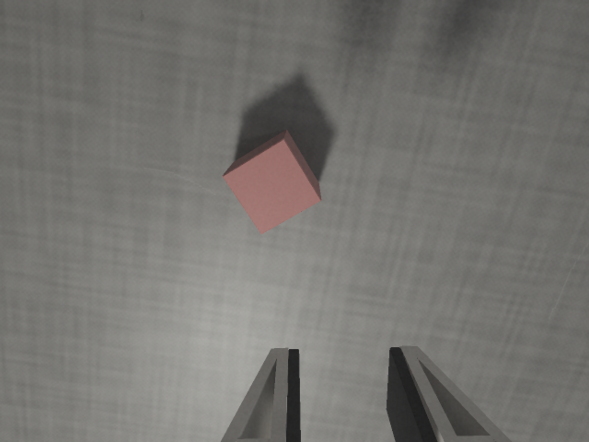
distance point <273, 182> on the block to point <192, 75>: 0.054 m
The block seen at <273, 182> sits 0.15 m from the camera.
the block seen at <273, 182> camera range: 0.15 m
